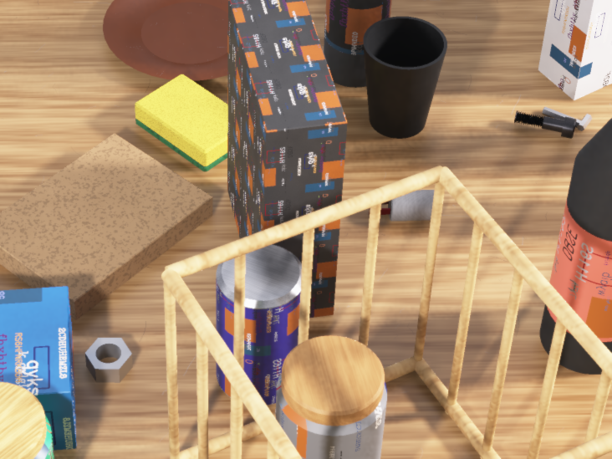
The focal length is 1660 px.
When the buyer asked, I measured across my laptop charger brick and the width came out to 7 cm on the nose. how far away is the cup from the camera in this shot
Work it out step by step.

Actual span ≈ 6.3 cm
Edges: (366, 77), (438, 77)
Apparent span = 438 − 366 = 72 px
Distance from the camera = focal length × actual span / apparent span = 1660 × 6.3 / 72 = 145.2 cm
